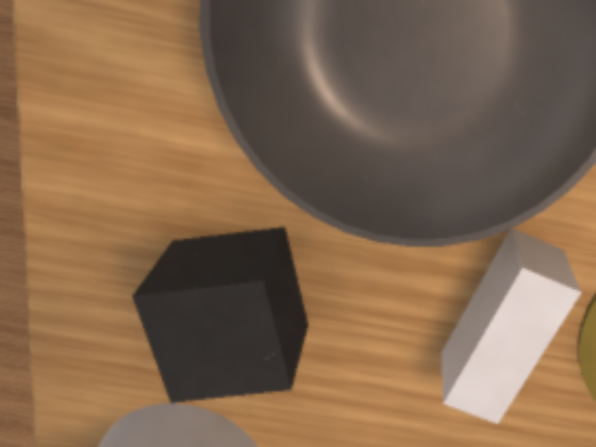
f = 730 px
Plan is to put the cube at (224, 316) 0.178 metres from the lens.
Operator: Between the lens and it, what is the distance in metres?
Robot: It's about 0.258 metres away.
